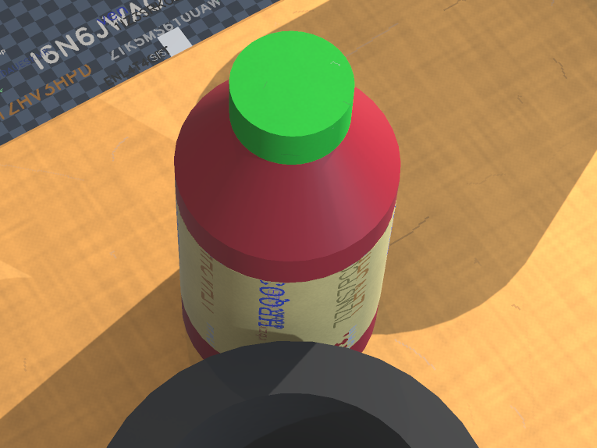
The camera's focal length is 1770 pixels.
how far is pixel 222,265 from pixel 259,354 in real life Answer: 0.028 meters.
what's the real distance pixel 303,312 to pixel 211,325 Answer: 0.035 meters.
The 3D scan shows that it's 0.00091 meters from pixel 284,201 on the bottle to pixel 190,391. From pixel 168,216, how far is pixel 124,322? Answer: 0.038 meters.
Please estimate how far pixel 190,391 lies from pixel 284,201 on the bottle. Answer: About 0.061 meters, going by the photo. Is 0.00091 meters a typo?
